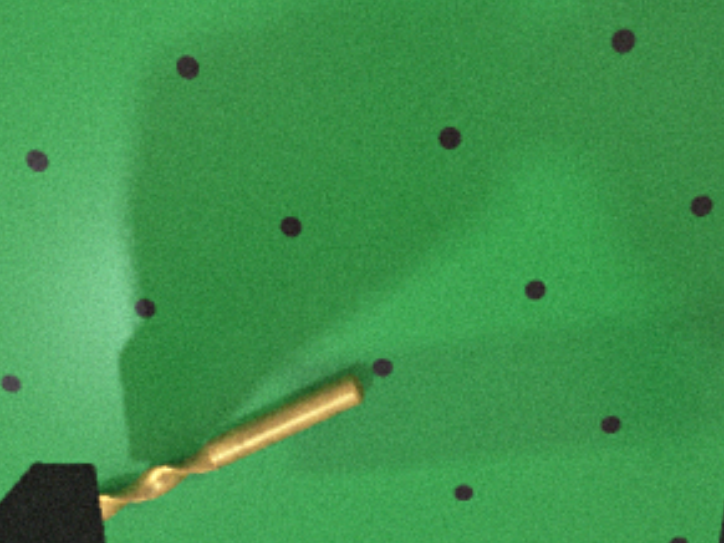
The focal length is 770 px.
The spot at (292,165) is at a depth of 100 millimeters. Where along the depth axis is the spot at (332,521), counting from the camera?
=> 120 millimeters.
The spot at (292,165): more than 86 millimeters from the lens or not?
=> yes
